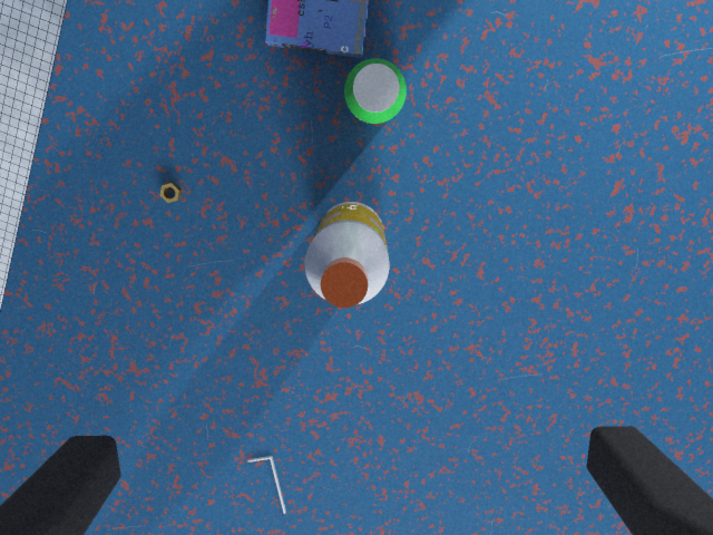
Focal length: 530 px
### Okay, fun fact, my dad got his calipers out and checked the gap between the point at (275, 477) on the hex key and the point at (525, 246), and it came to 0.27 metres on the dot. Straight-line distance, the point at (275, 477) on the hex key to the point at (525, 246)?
It comes to 0.27 metres.

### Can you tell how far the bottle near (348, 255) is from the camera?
The camera is 0.272 metres from the bottle near (348, 255).

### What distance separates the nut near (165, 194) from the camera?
The camera is 0.372 metres from the nut near (165, 194).

